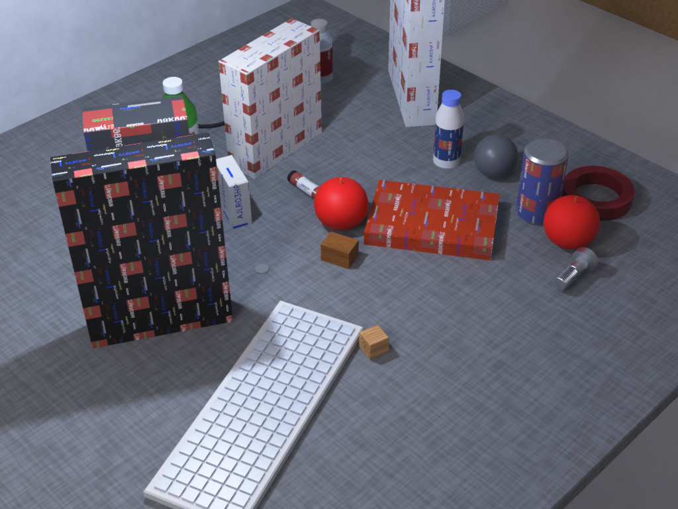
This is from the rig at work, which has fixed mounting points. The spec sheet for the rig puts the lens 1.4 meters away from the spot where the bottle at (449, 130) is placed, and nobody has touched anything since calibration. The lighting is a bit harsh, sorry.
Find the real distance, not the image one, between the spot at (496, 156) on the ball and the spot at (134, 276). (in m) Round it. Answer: A string stretched from the spot at (496, 156) on the ball to the spot at (134, 276) would measure 0.5 meters.
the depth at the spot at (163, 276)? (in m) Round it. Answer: Relative to the camera, the spot at (163, 276) sits at a depth of 1.1 meters.
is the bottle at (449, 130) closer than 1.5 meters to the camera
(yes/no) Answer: yes
